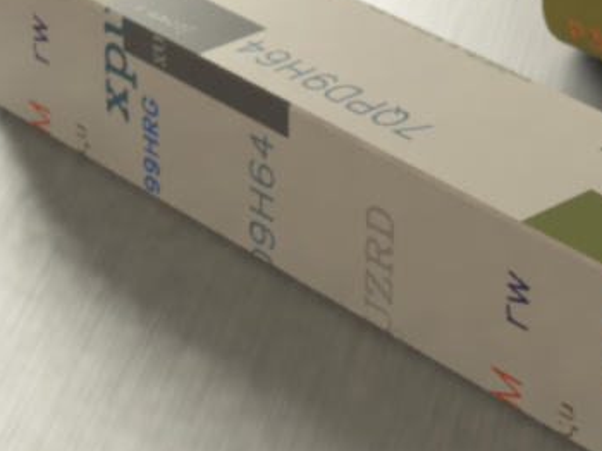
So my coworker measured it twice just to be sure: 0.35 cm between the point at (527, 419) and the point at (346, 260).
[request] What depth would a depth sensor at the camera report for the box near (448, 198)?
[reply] ~45.3 cm
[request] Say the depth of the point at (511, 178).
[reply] ~45.5 cm
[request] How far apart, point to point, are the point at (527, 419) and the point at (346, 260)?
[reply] That 0.35 cm doesn't fit this picture. I'd estimate 4.8 cm.
